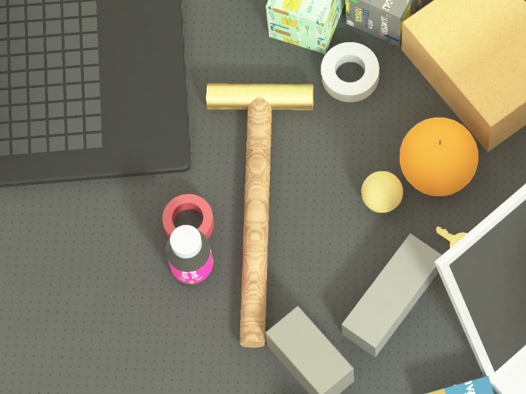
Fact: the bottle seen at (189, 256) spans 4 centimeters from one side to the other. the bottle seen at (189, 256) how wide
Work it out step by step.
Physical span = 4.0 cm (as stated)
Answer: 4.0 cm
